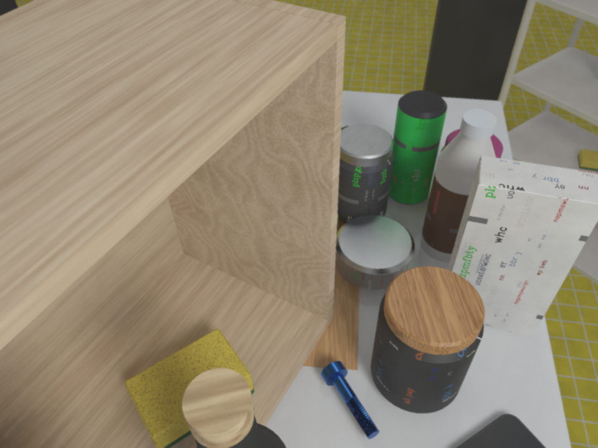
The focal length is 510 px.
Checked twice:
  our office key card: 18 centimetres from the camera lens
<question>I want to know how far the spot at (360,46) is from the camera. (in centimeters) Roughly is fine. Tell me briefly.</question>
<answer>253 centimetres.</answer>
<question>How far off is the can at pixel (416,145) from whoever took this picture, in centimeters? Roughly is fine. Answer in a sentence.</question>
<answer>It's roughly 57 centimetres from the lens.</answer>
